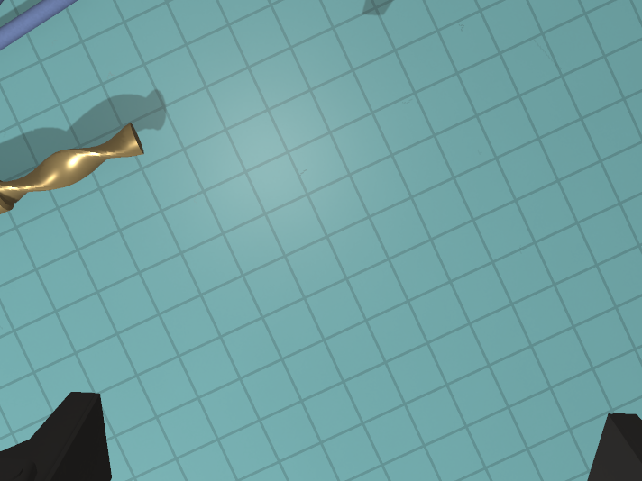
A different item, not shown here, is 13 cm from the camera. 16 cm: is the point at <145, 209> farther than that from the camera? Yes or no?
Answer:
yes
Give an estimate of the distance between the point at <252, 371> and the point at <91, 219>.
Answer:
8 cm
